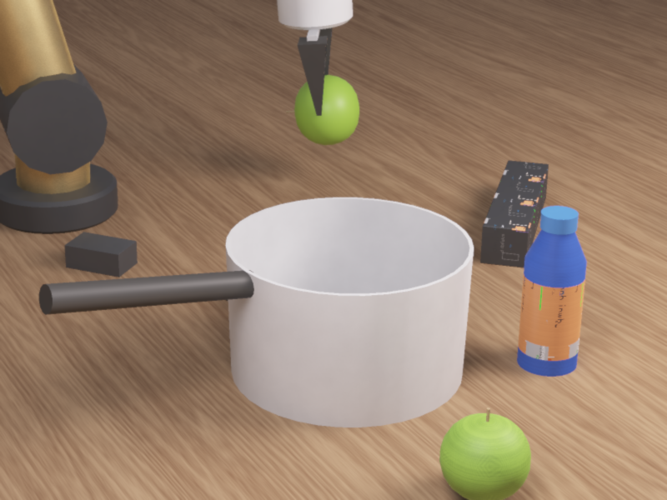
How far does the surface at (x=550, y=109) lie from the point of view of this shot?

72.3 in

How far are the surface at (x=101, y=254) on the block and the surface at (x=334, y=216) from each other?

9.8 in

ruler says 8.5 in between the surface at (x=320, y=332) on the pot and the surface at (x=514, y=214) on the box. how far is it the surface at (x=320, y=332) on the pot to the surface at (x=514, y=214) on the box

8.5 in

